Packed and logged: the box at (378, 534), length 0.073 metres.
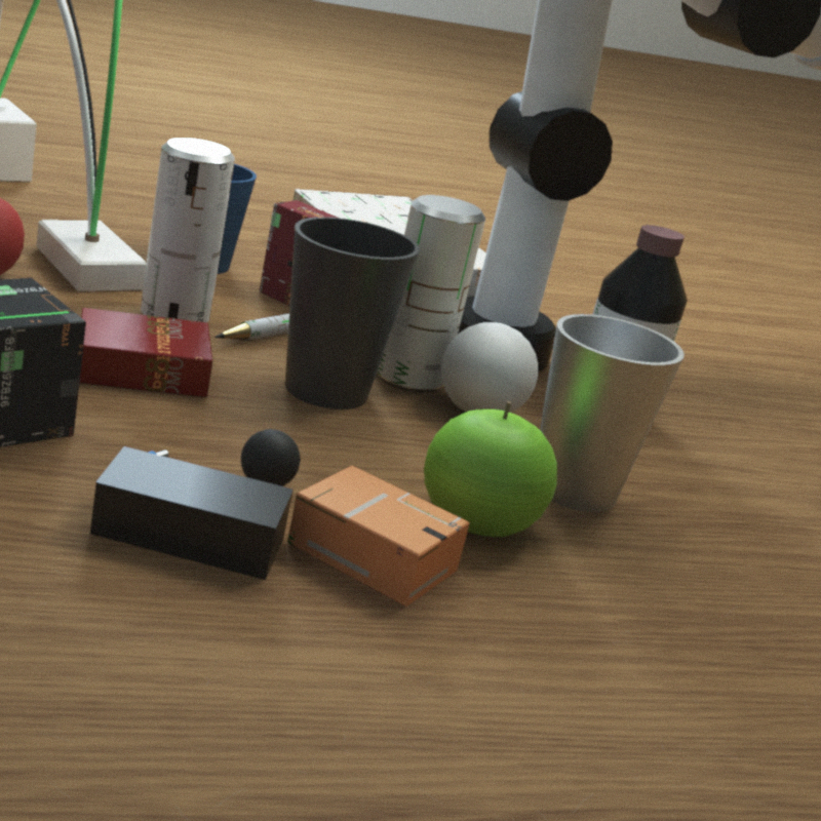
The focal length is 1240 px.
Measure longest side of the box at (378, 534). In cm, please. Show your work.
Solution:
Physical size = 7.3 cm, as given
So the length is 7.3 cm.
